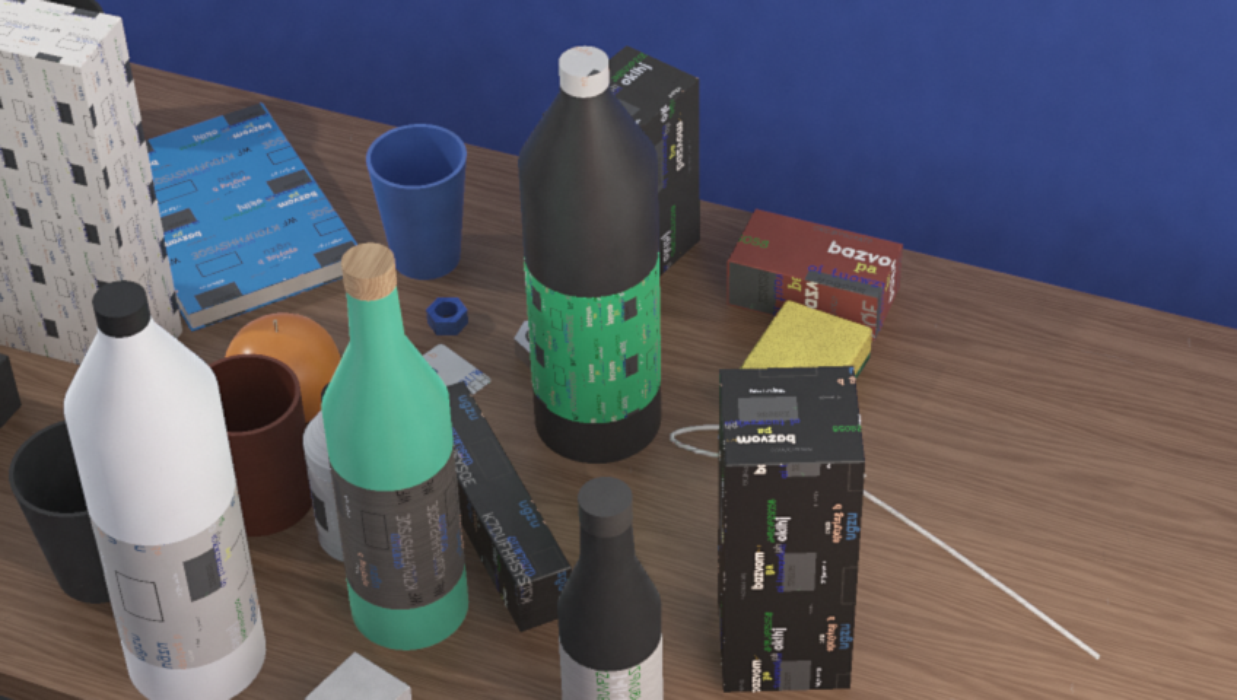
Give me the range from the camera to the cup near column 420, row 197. Around 1.81 m
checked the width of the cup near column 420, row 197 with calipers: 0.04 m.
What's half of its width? 0.02 m
